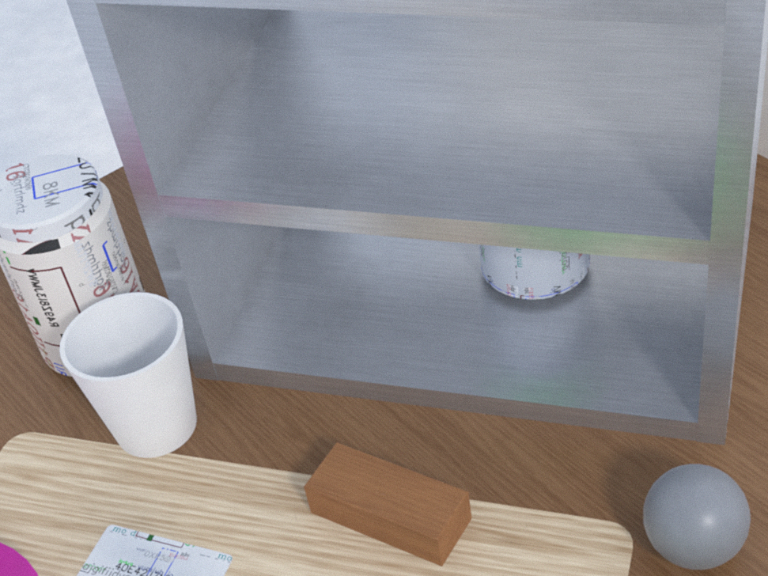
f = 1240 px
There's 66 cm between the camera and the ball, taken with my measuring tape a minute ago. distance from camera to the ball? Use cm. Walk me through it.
Distance from the camera = 66.0 cm (your figure)
So the depth is 66.0 cm.
